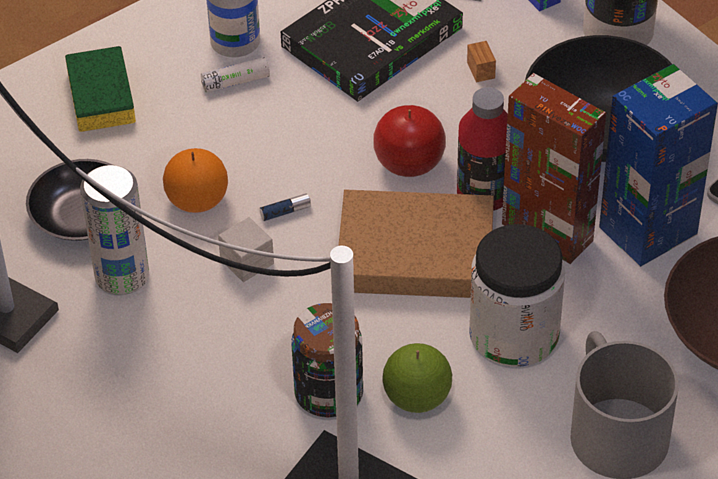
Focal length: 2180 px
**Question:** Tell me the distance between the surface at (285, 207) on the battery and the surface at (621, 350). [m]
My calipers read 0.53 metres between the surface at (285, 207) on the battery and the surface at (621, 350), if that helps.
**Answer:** 0.53

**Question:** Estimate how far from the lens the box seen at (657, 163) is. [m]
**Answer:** 2.71

